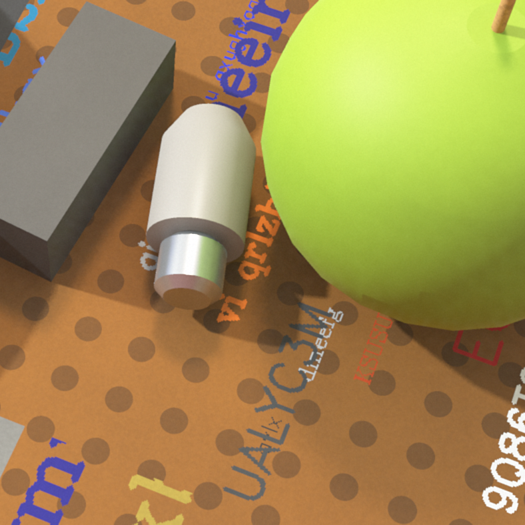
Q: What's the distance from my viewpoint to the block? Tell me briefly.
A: 313 millimetres or so.
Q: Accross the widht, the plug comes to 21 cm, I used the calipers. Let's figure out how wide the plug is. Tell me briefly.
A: I think there's been a mix-up: it looks like 21 millimetres, not 21 cm.
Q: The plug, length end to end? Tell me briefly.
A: It's about 47 millimetres long.
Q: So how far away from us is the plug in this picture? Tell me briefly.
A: The camera is 303 millimetres from the plug.
